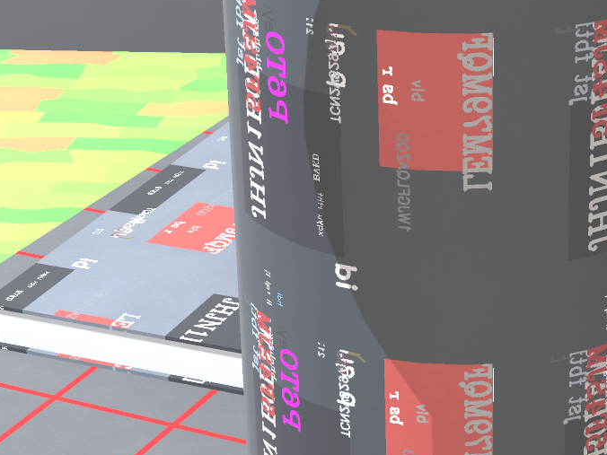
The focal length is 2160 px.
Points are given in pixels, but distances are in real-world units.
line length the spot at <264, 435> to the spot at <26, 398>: 15.8 cm
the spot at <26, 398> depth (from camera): 50.1 cm
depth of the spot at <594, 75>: 31 cm
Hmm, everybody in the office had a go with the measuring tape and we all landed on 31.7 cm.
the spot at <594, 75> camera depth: 31.7 cm
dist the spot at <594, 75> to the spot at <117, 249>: 26.1 cm
